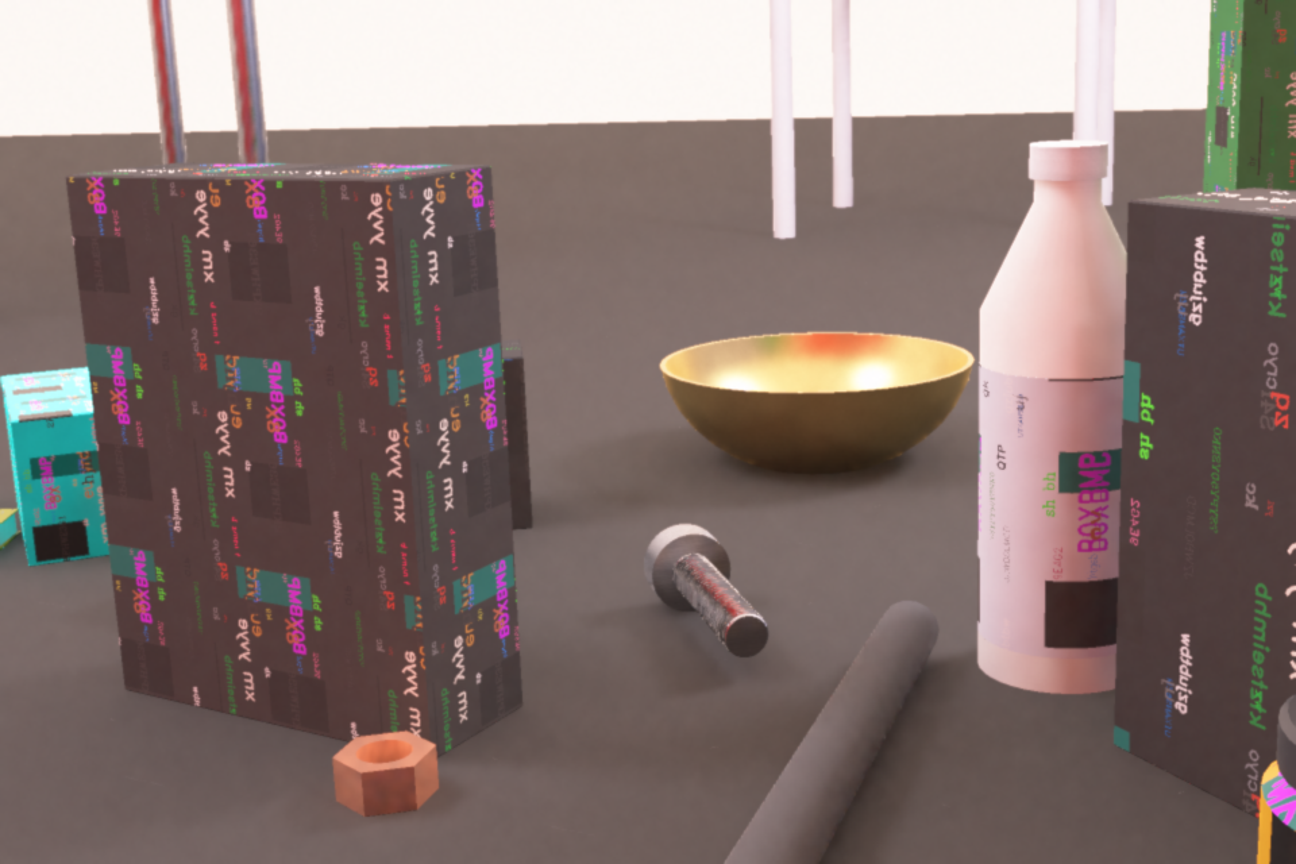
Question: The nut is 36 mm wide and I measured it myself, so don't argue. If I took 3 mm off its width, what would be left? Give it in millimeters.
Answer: 33 mm.

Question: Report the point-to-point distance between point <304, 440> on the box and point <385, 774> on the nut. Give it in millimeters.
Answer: 130 mm.

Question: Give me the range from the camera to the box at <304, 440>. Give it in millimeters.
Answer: 634 mm.

